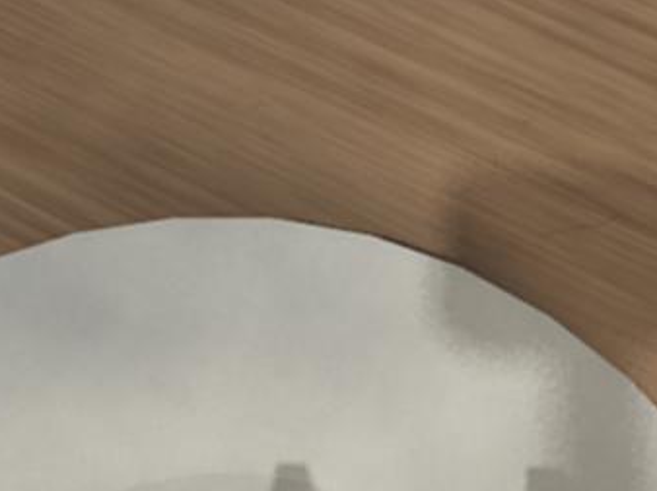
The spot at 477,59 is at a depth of 0.204 meters.
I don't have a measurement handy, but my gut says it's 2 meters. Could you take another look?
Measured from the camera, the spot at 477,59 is 0.204 meters away.
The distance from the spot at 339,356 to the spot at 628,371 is 0.072 meters.
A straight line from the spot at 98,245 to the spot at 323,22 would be 0.09 meters long.
